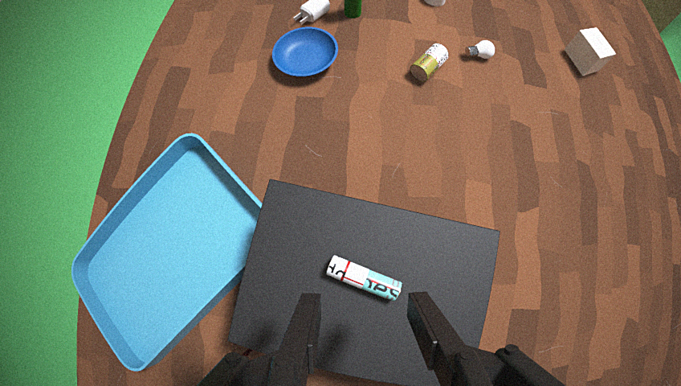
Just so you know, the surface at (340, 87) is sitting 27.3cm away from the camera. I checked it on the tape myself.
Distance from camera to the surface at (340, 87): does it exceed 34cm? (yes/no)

No

